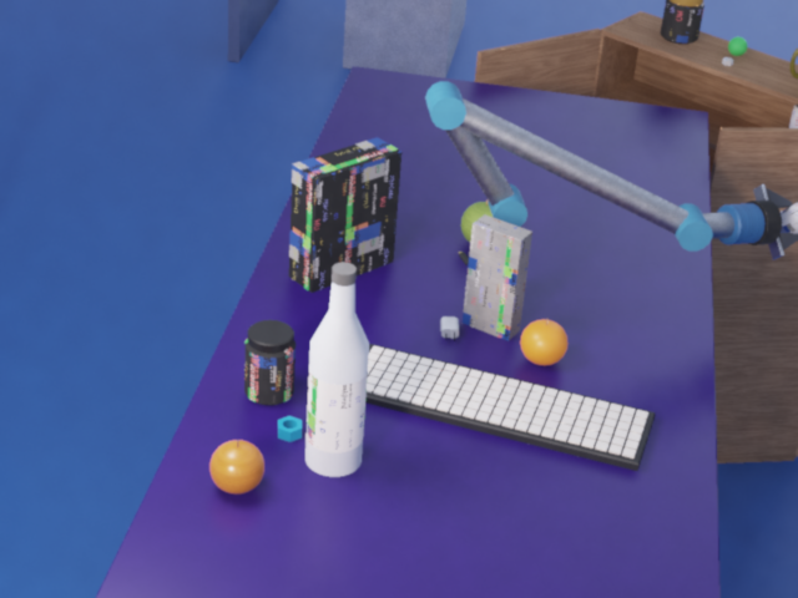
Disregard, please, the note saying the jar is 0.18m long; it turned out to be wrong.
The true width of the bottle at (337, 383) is 0.07m.
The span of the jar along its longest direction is 0.12m.
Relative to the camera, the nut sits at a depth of 2.07m.
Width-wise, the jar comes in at 0.07m.
